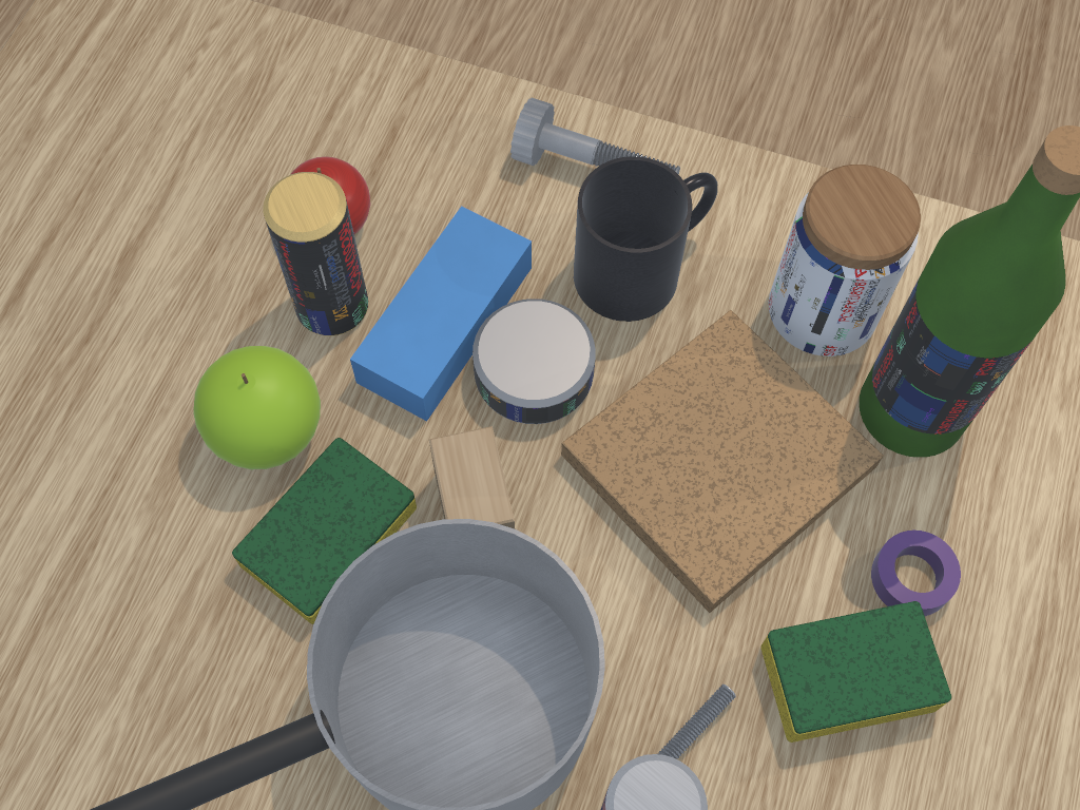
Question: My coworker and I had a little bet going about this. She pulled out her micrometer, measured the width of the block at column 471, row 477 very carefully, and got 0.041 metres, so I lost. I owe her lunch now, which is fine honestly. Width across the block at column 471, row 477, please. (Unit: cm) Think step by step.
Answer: Real size = 4.1 cm (as stated)
So the width is 4.1 cm.
